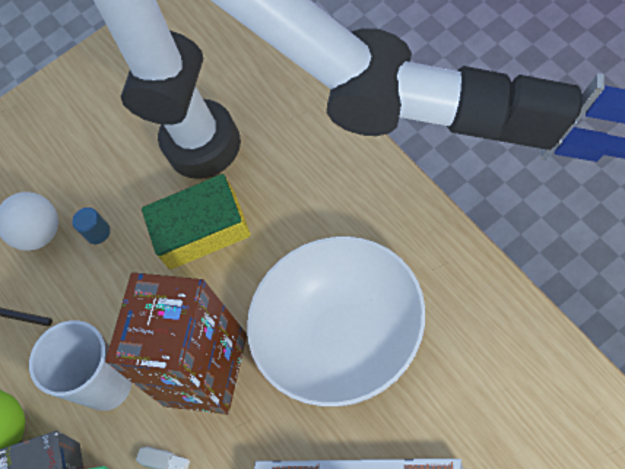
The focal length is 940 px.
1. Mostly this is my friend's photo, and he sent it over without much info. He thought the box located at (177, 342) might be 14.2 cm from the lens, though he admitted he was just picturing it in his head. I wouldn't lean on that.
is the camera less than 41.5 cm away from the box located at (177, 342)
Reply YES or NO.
NO
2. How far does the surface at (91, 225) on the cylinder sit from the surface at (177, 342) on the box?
approx. 23.1 cm
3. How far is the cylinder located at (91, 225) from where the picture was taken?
approx. 92.2 cm
